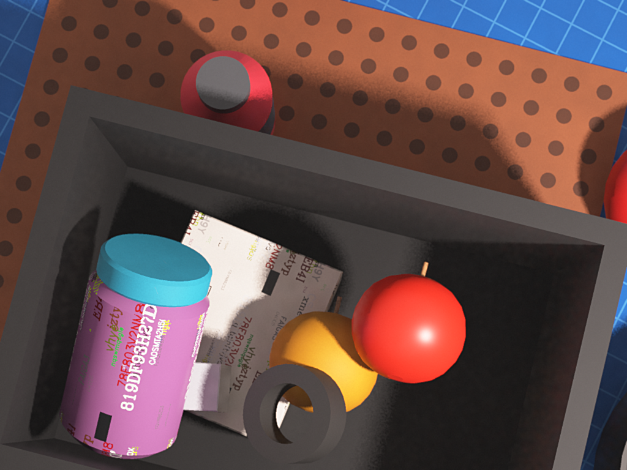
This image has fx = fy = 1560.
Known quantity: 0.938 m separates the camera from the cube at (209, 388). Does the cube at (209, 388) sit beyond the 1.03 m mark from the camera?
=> No
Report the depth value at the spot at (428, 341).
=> Approx. 0.874 m
